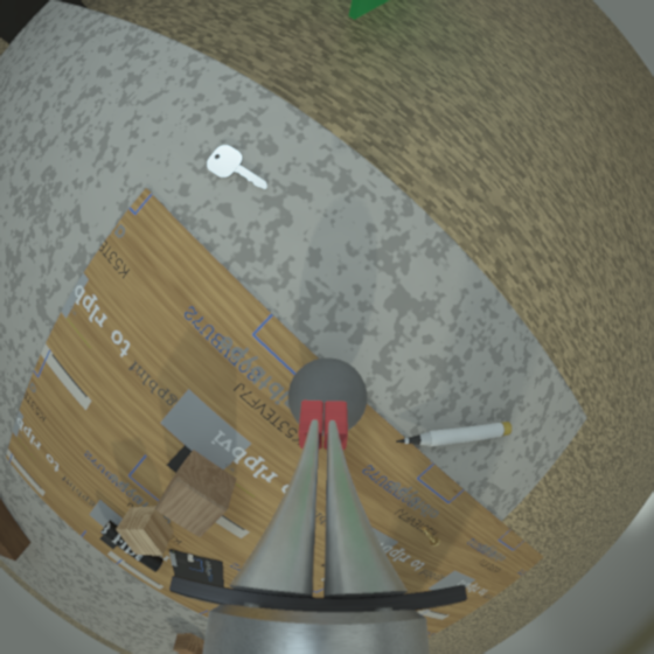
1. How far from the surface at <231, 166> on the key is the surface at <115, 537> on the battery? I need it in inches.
Approx. 13 inches.
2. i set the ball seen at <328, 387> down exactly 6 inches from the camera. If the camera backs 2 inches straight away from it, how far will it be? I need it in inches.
8 inches.
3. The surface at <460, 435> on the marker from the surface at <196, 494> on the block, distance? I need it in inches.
Approx. 7 inches.
